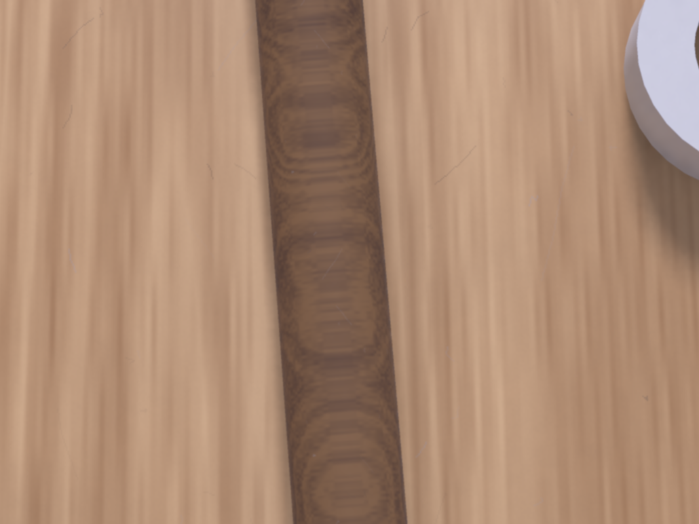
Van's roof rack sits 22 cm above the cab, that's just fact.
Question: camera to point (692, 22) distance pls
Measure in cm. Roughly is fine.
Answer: 40 cm.

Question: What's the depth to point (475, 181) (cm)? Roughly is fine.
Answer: 41 cm.

